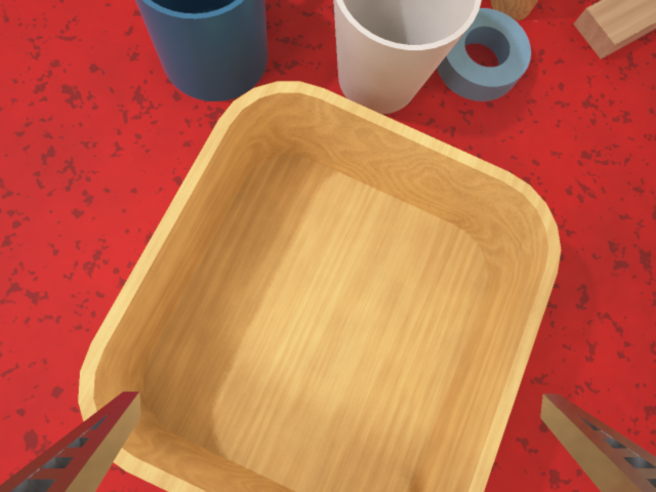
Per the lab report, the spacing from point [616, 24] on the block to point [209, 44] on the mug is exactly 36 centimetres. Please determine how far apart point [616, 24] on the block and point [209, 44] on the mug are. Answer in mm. 360 mm
